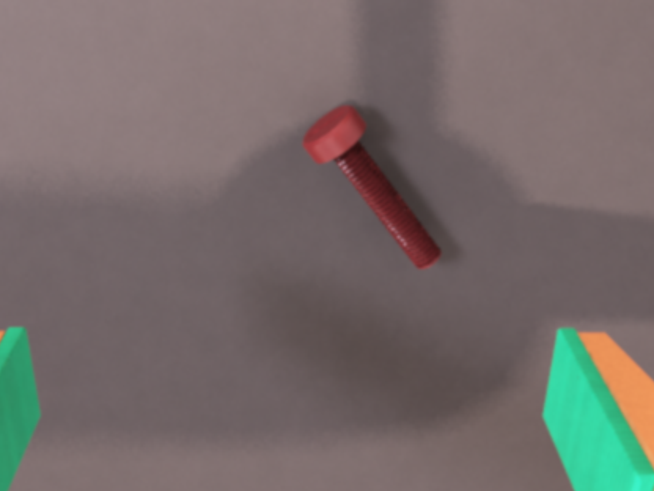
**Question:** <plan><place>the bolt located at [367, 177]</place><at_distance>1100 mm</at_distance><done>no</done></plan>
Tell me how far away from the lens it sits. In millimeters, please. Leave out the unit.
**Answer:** 153

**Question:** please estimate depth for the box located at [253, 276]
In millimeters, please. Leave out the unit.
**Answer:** 171

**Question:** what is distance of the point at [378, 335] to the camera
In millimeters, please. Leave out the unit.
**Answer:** 178

